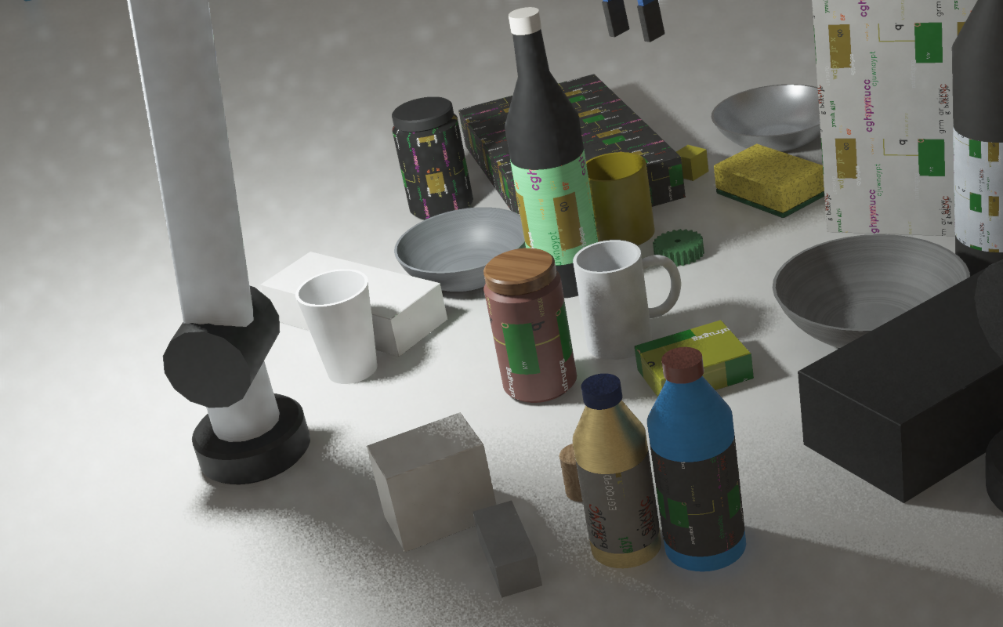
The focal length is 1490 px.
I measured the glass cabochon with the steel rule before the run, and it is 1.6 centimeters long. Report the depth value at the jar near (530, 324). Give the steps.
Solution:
Physical size ≈ 14.4 cm
Edge pixels: (516, 249), (542, 401)
Apparent size = √((542 - 516)² + (401 - 249)²) = 154 px
Distance from the camera = focal length · physical size / apparent size = 1490 · 14.4 / 154 = 139.3 cm
